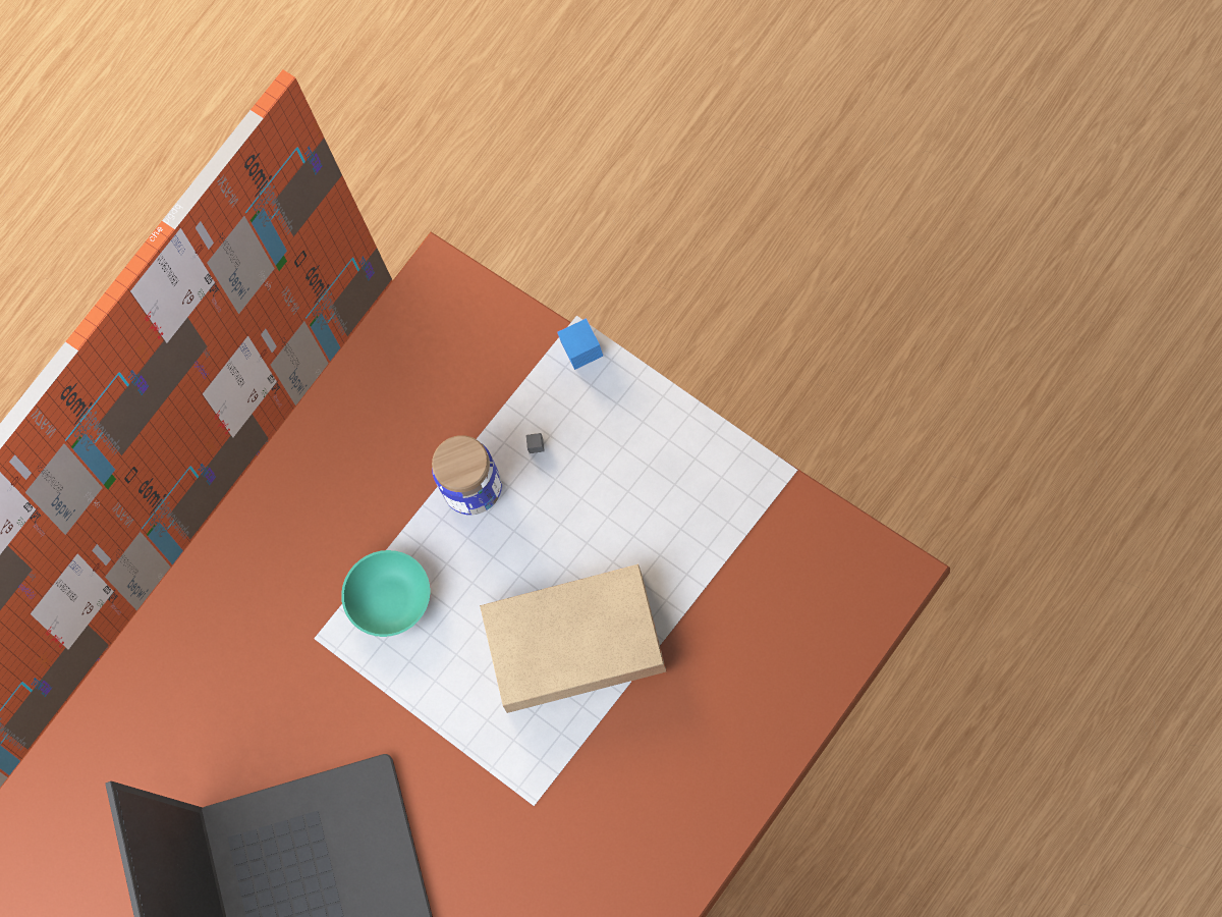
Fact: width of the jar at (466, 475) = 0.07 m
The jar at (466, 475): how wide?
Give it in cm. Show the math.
True size = 7.0 cm (as stated)
So the width is 7.0 cm.
